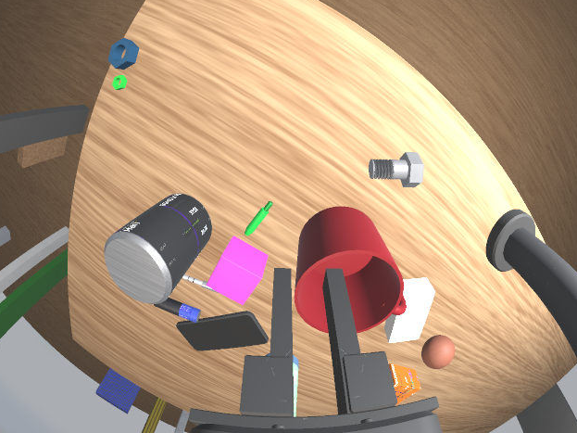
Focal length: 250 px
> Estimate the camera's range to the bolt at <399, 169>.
21.7 centimeters.
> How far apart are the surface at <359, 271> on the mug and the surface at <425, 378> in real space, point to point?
34.4 centimeters.
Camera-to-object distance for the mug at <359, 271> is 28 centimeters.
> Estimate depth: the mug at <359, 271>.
28 centimeters.
